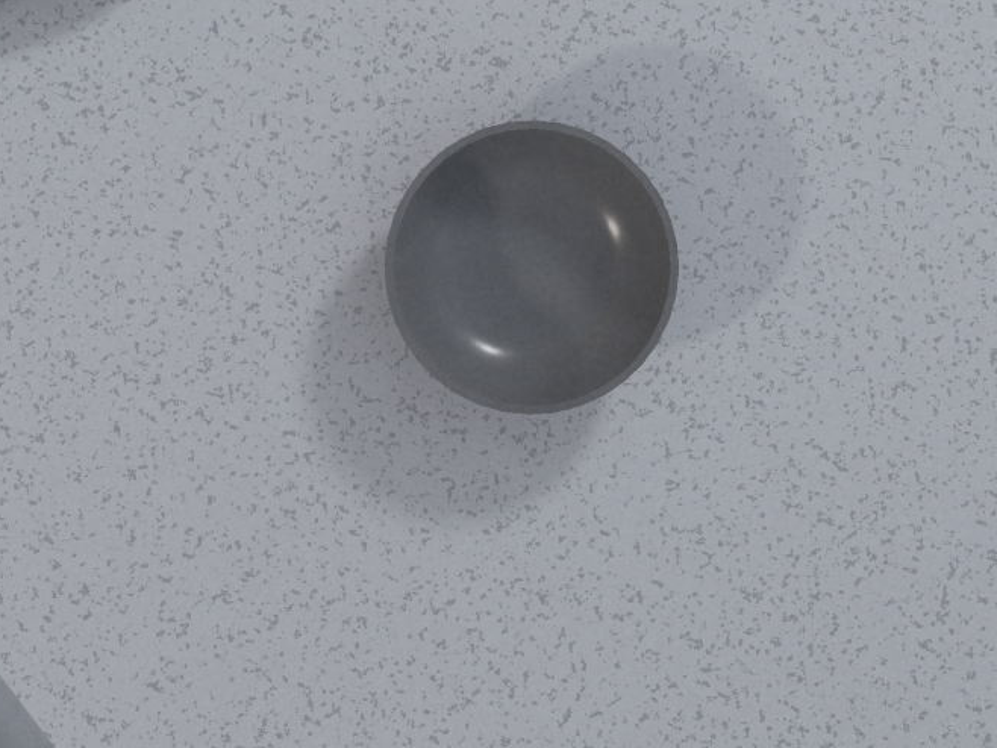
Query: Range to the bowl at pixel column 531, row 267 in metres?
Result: Approx. 1.73m.
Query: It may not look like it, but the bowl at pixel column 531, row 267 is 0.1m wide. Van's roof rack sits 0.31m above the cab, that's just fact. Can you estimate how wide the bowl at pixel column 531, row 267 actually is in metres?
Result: 0.1m.
